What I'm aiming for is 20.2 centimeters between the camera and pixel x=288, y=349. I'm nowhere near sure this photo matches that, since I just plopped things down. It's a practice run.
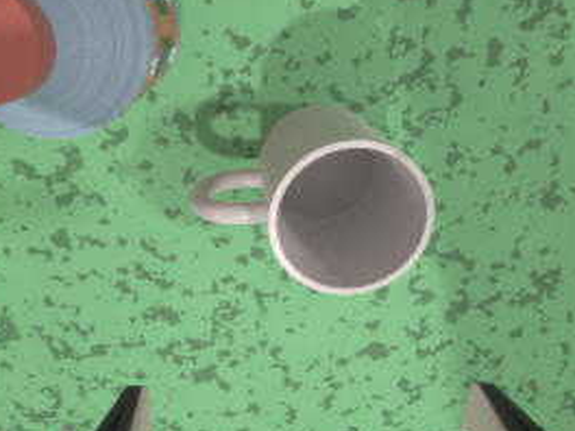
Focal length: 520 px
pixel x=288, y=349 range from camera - 34.8 centimeters
